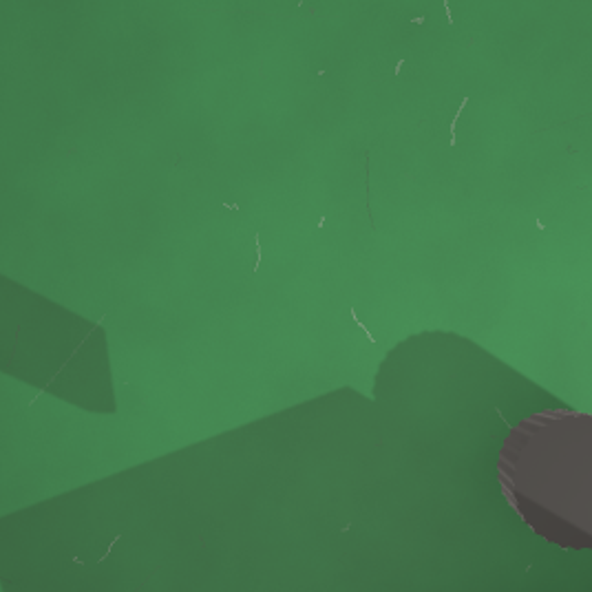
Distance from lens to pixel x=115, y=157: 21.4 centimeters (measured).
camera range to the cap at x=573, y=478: 14 centimeters.
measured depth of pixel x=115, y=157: 21.4 centimeters.
